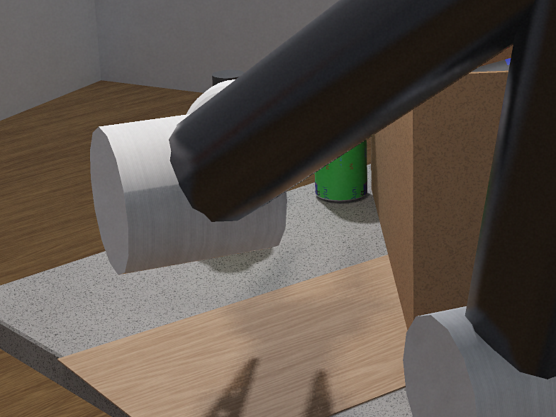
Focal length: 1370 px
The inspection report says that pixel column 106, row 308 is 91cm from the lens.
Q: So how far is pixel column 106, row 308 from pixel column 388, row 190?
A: 21cm
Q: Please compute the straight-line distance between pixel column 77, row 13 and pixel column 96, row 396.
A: 323.1cm
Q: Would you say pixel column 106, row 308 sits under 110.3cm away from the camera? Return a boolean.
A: true
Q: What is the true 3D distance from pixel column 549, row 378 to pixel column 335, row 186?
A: 50.5cm
